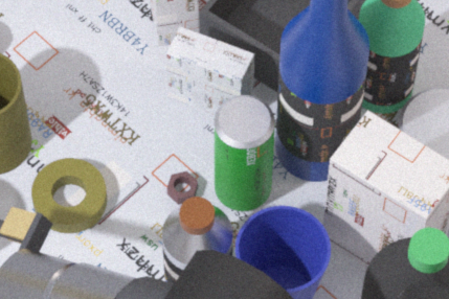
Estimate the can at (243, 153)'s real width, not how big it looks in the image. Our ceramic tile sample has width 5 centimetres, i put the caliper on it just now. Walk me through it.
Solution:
Distance ≈ 169.2 cm
Edge pixels: (215, 153), (272, 153)
Span in pixels = 272 - 215 = 57 px
Focal length ≈ 1930 px
True span = distance × span in pixels / focal length = 169.2 × 57 / 1930 = 5.0 cm
